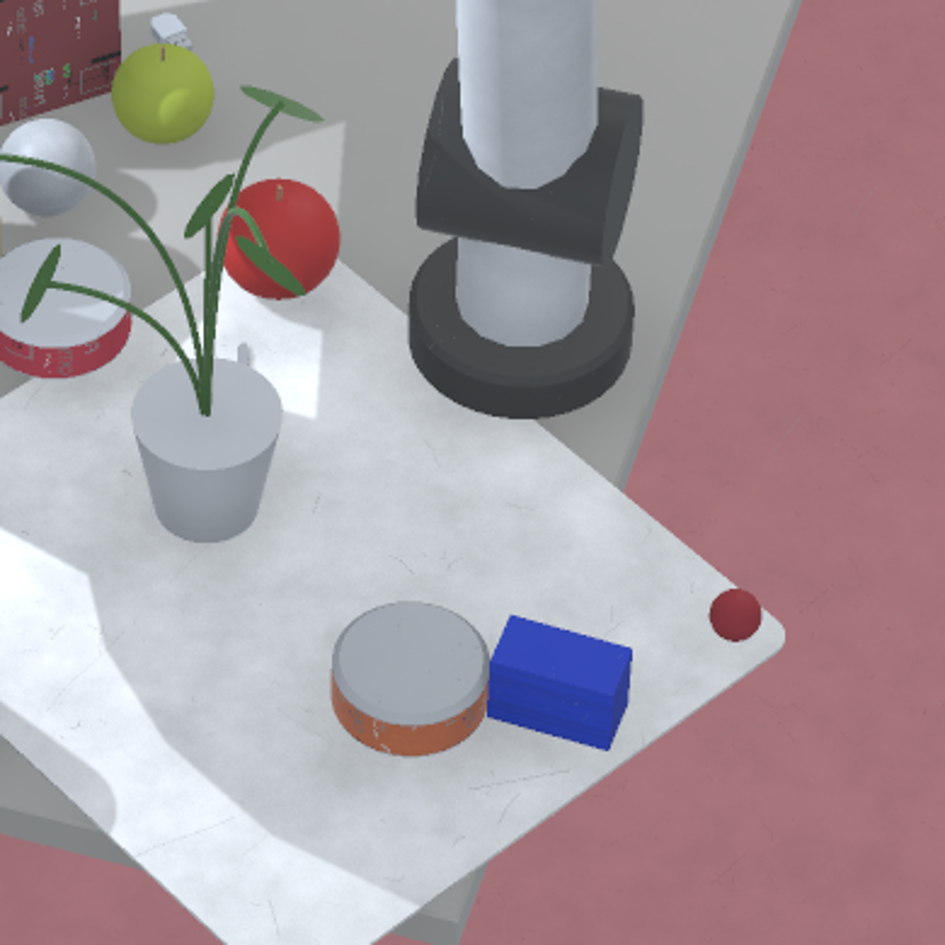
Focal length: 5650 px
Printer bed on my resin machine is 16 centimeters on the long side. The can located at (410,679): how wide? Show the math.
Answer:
Distance from the camera: about 300.6 cm
Opposite edges: (333, 678), (488, 678)
Apparent size = 488 - 333 = 155 px
Physical size = distance from the camera * apparent size / focal length = 300.6 * 155 / 5650 = 8.2 cm
